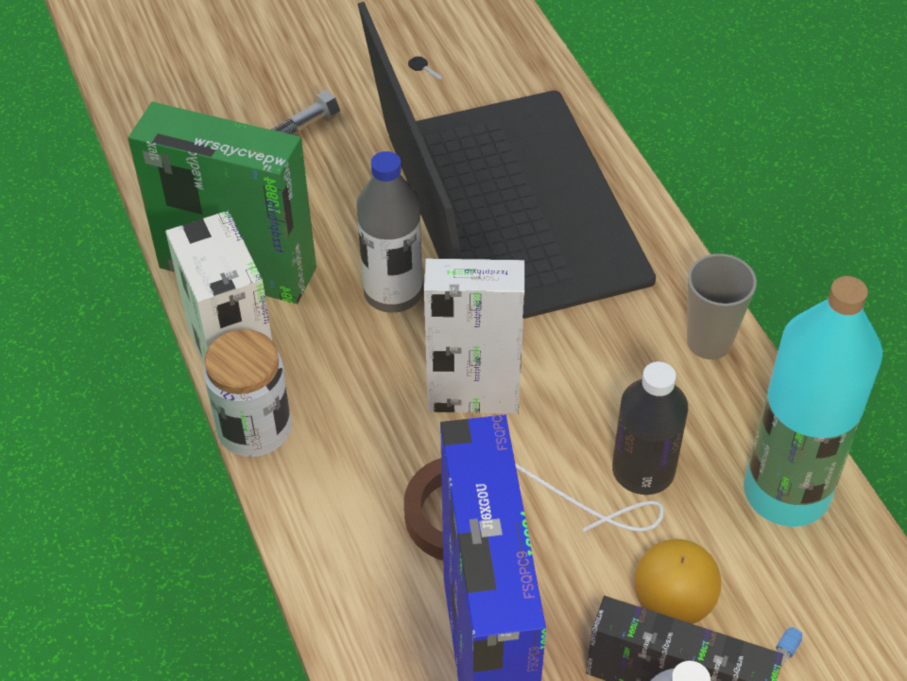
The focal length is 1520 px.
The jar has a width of 0.08 metres.
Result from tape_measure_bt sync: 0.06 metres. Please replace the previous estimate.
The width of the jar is 0.06 metres.
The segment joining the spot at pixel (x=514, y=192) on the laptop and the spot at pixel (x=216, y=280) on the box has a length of 0.34 metres.
